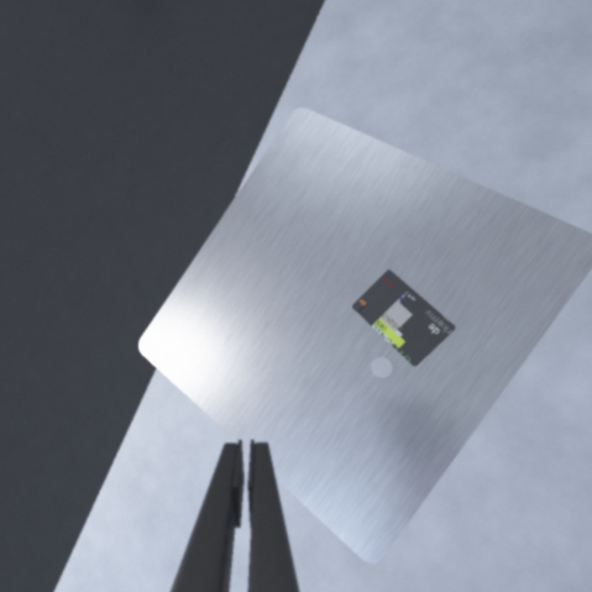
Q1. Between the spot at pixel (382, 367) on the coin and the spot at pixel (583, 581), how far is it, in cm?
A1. 21.8 centimeters

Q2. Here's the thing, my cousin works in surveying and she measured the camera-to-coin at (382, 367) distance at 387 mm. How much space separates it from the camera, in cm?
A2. 38.7 centimeters

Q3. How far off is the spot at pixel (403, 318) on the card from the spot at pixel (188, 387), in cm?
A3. 24.9 centimeters

